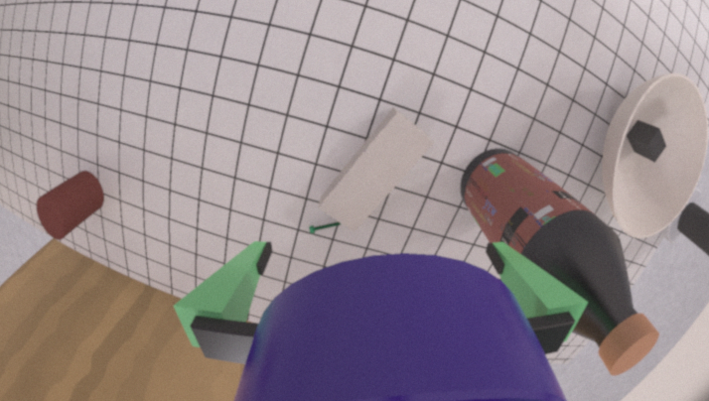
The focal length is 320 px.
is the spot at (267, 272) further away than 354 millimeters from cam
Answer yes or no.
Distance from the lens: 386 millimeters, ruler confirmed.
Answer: Yes.
